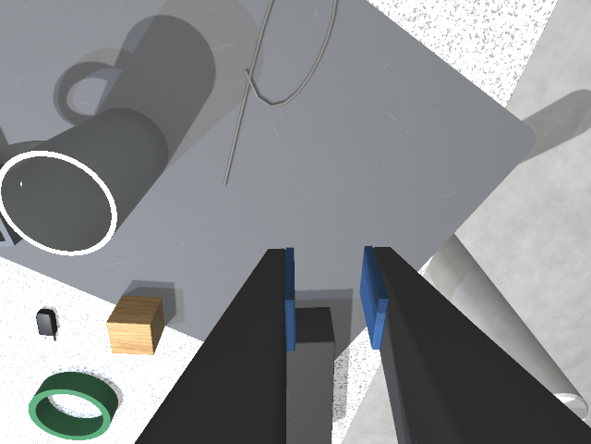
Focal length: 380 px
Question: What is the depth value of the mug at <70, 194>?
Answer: 28.5cm.

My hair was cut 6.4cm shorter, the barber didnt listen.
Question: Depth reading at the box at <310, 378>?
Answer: 39cm.

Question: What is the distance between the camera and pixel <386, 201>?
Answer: 35.6cm.

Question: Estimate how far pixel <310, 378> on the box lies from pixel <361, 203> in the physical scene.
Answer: 18.5cm.

